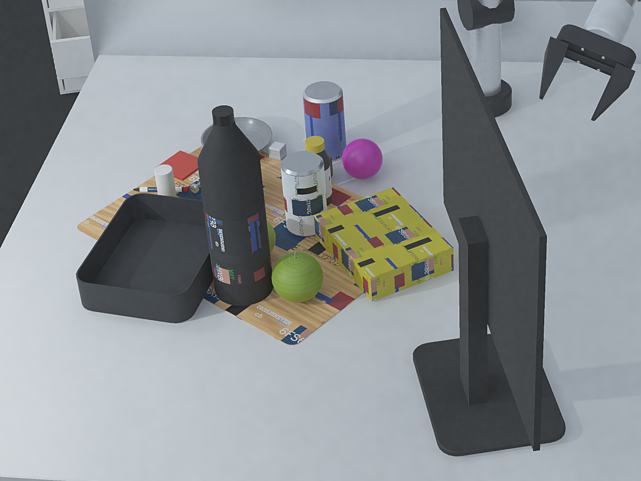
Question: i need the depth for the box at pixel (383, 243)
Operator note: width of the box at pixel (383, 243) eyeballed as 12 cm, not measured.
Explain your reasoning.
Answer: Real size: about 15.1 cm
Edge pixels: (336, 260), (430, 225)
Apparent size = sqrt((430 - 336)^2 + (260 - 225)^2) = 100 px
Focal length: about 1500 px
Distance from the camera = focal length * real size / apparent size = 1500 * 15.1 / 100 = 226.5 cm
